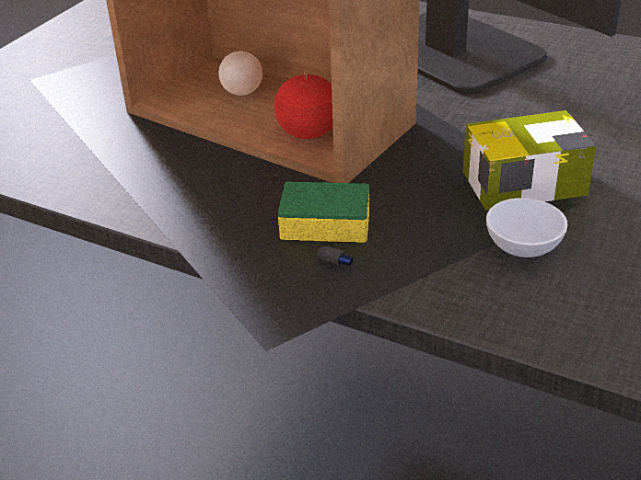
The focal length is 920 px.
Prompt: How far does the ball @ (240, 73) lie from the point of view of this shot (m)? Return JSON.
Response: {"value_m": 1.167}

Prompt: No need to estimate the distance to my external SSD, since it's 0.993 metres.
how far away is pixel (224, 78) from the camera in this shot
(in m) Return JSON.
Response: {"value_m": 1.177}

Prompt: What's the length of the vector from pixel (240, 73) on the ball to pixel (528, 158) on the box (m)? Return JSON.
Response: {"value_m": 0.395}

